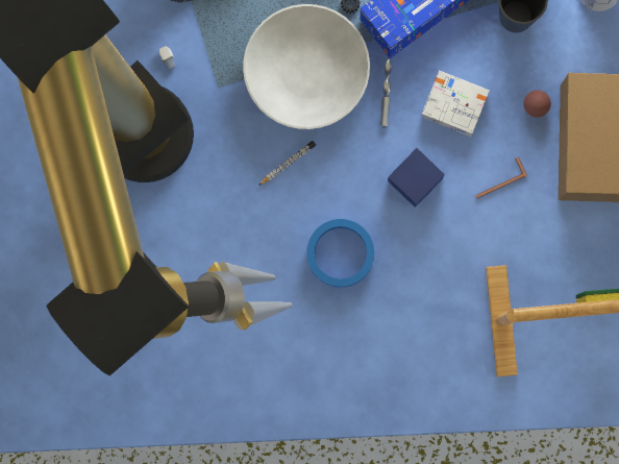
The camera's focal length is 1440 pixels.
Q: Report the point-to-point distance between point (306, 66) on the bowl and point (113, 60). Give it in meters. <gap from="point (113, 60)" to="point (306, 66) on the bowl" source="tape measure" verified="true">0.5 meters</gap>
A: 0.5
